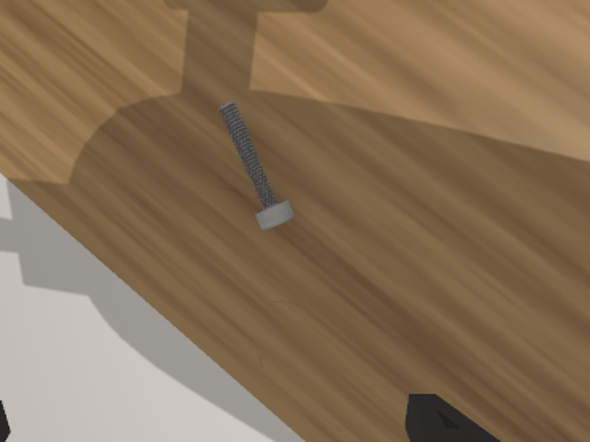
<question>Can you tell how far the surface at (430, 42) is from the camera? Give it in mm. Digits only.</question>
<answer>119</answer>
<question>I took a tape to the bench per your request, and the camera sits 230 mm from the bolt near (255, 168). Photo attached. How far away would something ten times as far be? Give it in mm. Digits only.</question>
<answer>2300</answer>
